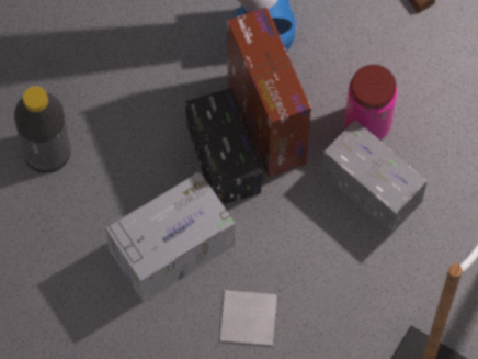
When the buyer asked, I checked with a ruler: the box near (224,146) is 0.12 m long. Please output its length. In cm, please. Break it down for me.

Real size: about 12.0 cm (as stated)
No estimate is needed, so the answer is 12.0 cm.
